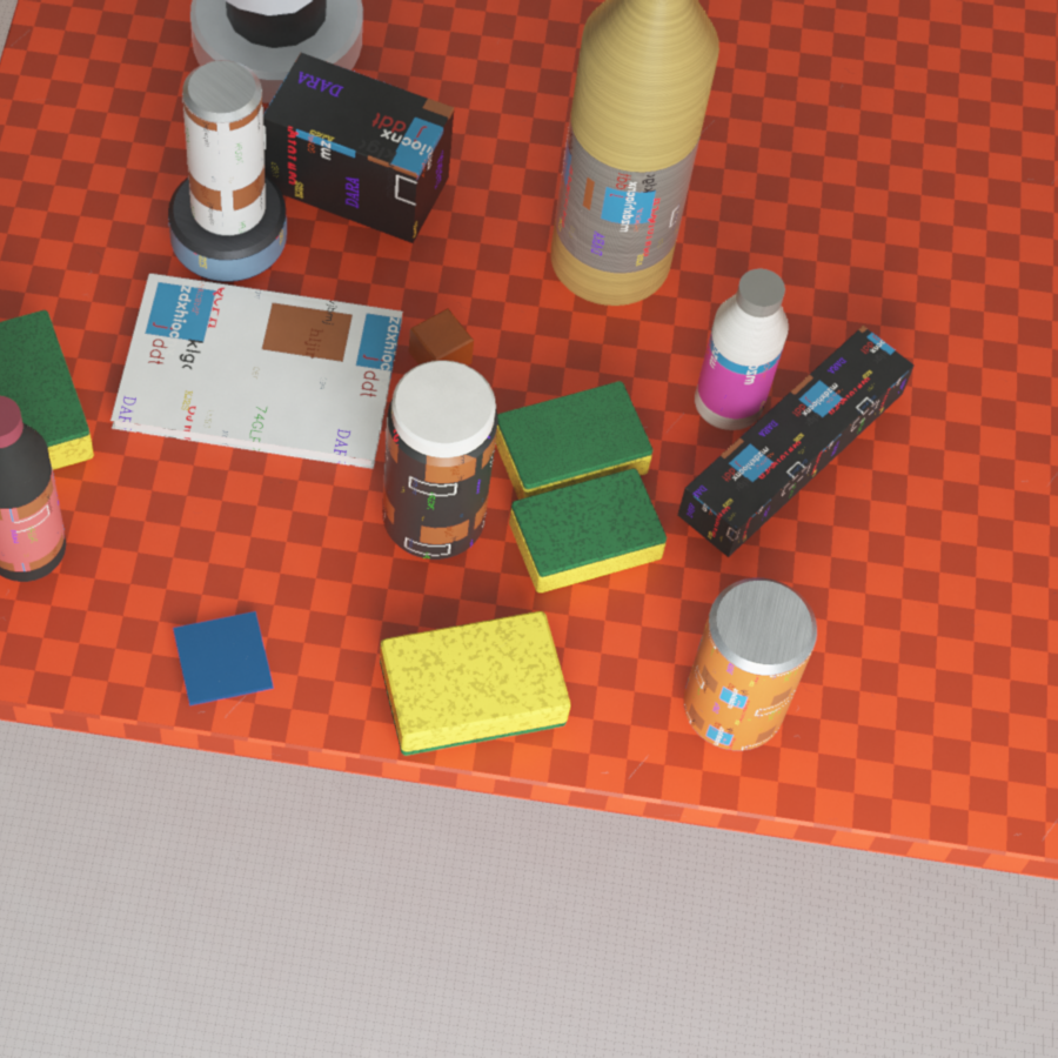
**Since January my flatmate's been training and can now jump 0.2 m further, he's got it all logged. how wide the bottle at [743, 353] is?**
I'd estimate 0.05 m.

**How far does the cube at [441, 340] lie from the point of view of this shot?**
Maybe 1.63 m.

